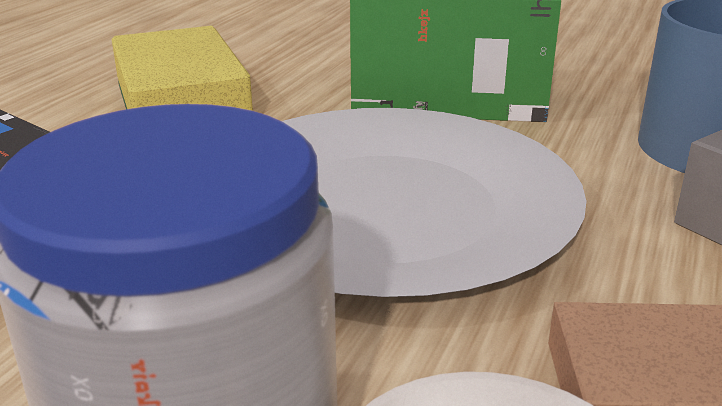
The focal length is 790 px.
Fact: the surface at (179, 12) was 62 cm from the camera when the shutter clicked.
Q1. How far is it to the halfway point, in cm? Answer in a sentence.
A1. It works out to 31 cm.

